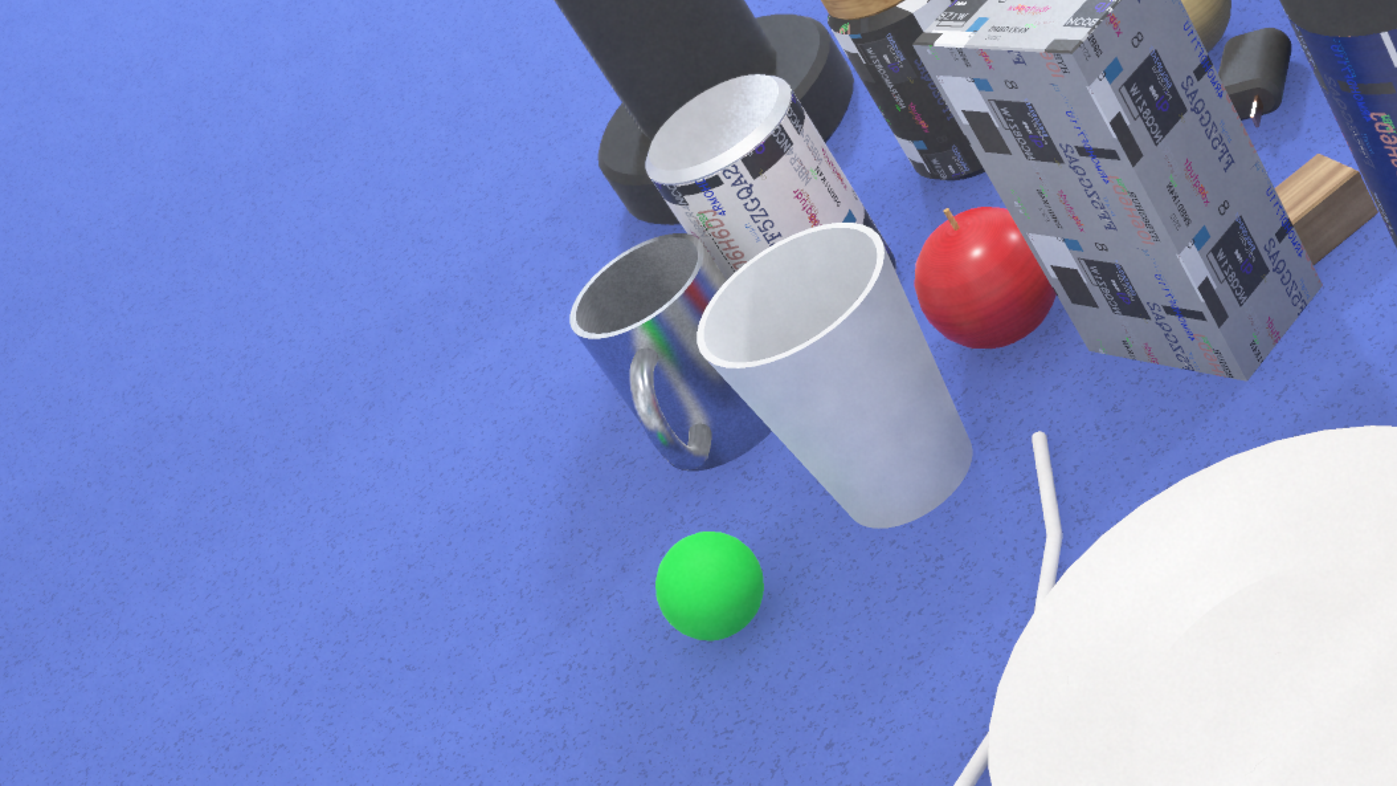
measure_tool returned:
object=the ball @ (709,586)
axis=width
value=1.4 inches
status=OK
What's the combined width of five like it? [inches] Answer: 7 inches
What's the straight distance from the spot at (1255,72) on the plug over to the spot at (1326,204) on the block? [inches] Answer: 4 inches
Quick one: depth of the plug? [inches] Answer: 34.6 inches
